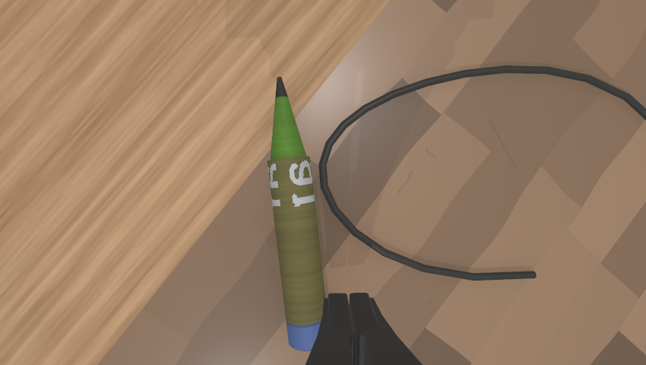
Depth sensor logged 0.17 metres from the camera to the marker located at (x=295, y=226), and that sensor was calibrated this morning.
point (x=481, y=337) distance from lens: 0.209 metres
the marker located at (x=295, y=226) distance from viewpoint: 0.17 metres
